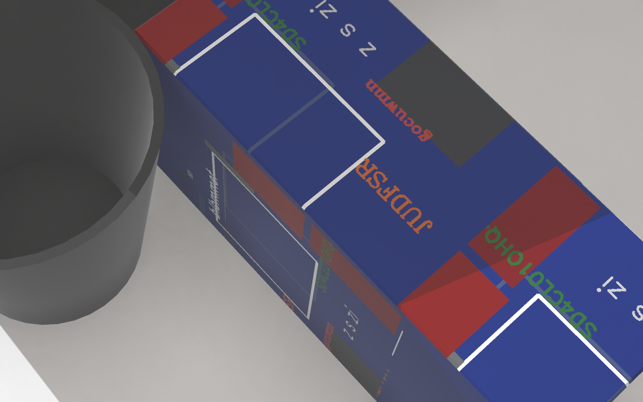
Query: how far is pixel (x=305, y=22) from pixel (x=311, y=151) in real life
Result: ~42 millimeters.
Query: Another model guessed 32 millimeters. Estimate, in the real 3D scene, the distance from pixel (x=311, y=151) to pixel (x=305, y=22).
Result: ~42 millimeters.
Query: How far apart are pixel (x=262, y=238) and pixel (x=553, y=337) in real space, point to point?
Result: ~106 millimeters.
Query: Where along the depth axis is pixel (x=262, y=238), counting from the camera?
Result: ~371 millimeters.
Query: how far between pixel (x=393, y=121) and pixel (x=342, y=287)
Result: ~50 millimeters.
